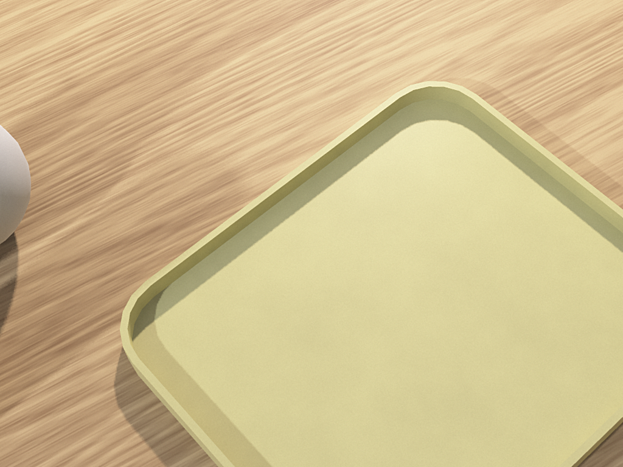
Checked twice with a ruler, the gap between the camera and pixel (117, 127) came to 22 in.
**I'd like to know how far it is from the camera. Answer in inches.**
22 in

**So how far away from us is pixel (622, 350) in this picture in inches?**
18.8 in

